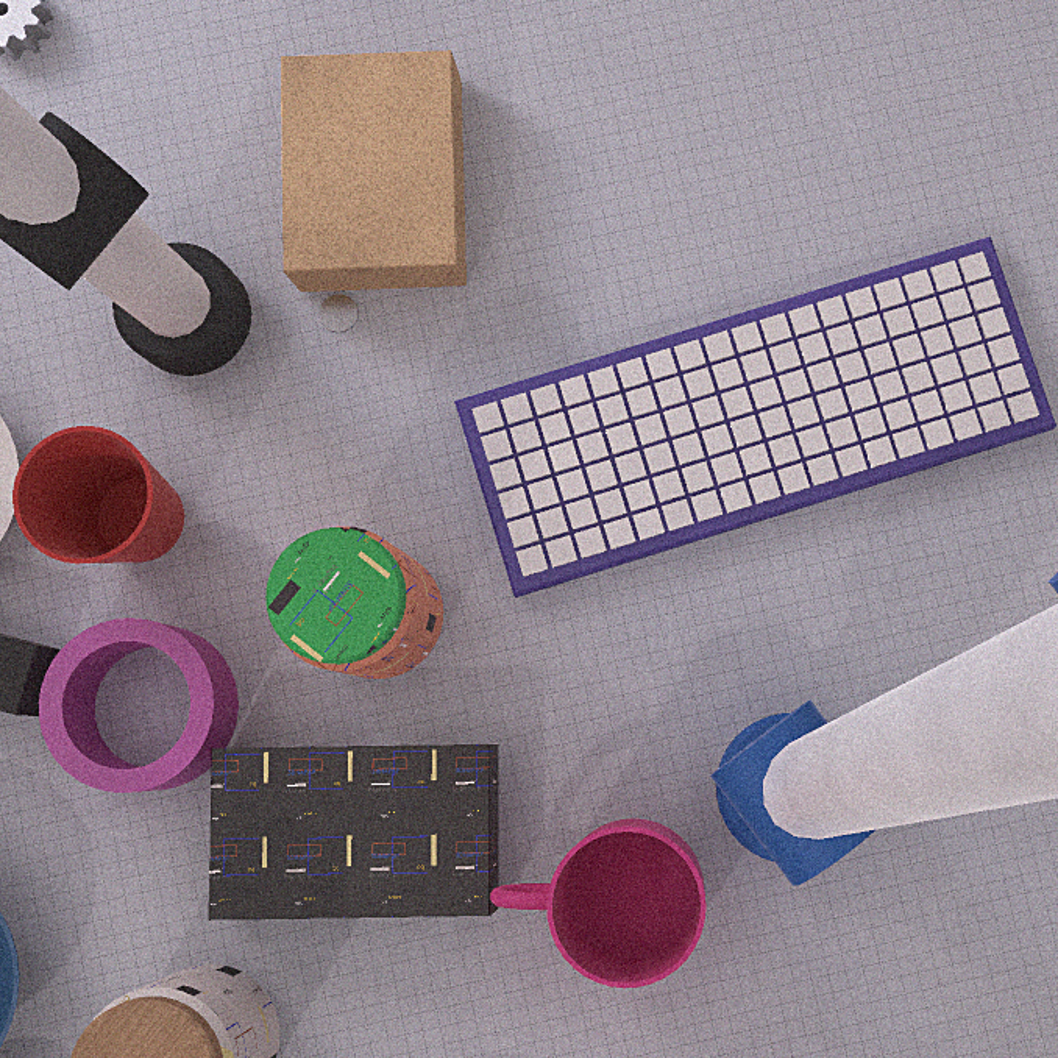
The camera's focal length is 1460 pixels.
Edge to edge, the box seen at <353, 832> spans 10 centimetres.
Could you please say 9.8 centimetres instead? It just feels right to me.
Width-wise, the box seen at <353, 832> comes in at 10 centimetres.
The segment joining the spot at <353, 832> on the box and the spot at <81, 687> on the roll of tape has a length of 19.2 centimetres.
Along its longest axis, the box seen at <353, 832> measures 16.9 centimetres.
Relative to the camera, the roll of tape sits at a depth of 88.7 centimetres.
